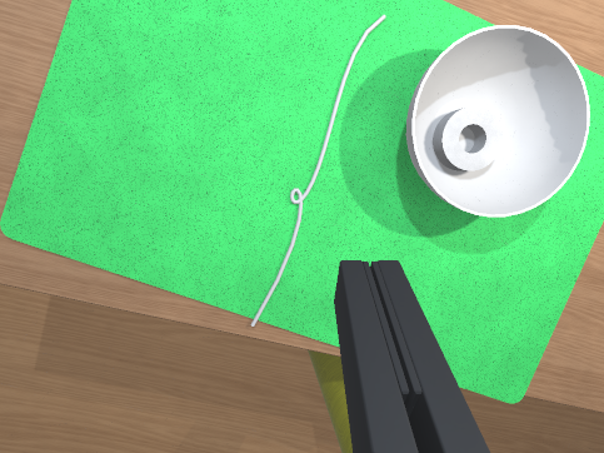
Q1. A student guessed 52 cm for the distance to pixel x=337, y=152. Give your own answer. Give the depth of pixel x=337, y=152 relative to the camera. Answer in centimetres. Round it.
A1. Roughly 38 cm.

